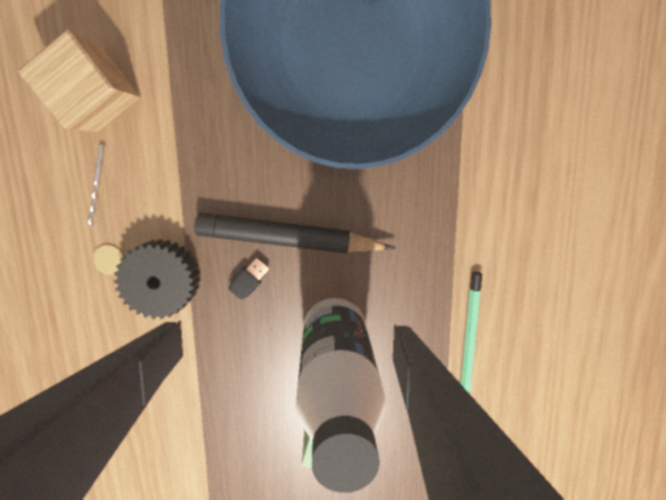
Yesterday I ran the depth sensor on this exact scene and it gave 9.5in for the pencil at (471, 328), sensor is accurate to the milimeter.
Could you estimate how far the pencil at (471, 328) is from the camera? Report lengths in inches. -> 9.5in
